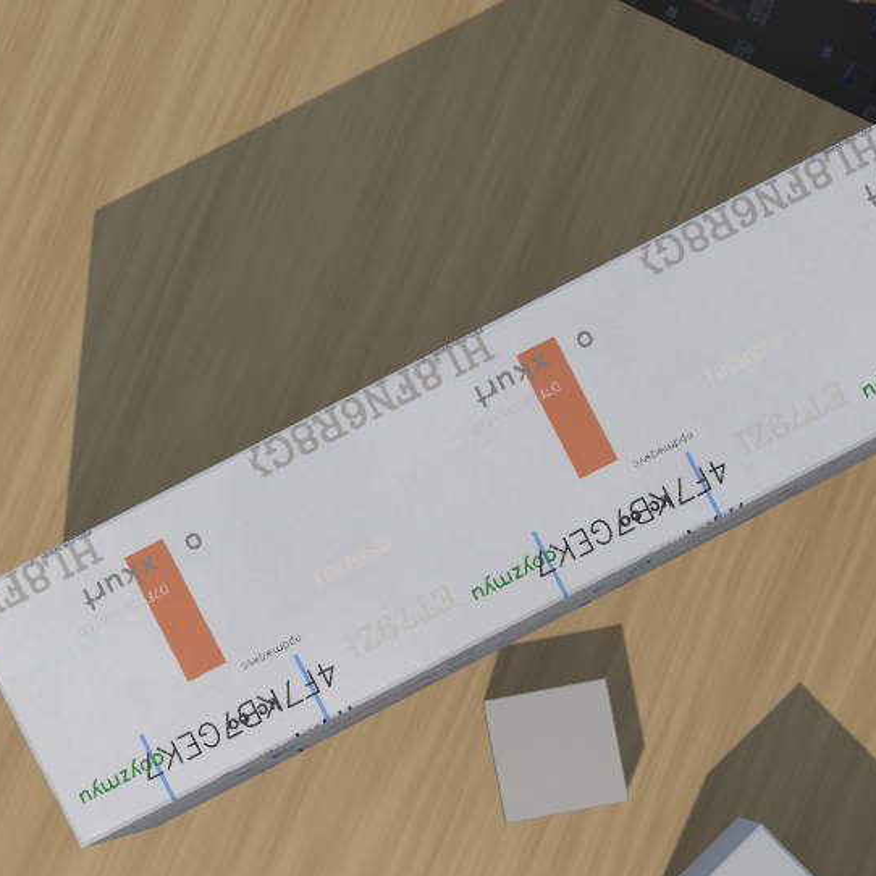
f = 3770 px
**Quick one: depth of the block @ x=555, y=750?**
89.1 cm

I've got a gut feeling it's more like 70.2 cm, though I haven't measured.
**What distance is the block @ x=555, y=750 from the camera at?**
89.1 cm

